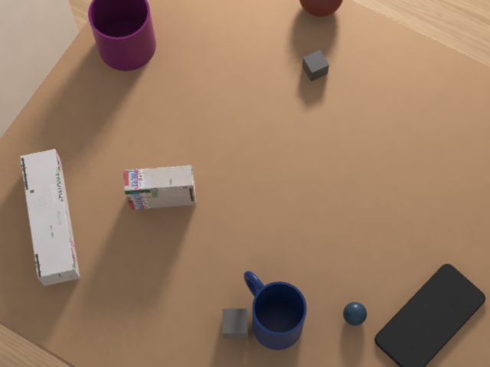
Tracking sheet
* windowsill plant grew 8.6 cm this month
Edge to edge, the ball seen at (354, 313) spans 3 cm.
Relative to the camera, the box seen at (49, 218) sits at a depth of 122 cm.
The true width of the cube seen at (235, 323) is 3 cm.
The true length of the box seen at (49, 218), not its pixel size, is 18 cm.
